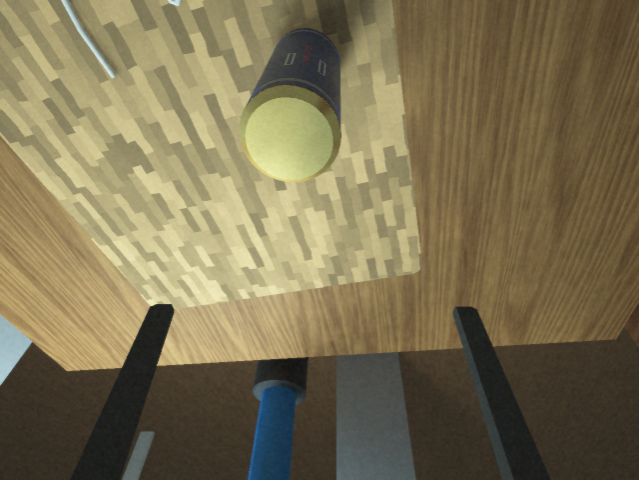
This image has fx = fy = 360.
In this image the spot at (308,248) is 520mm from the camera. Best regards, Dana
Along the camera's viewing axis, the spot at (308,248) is 520mm out.
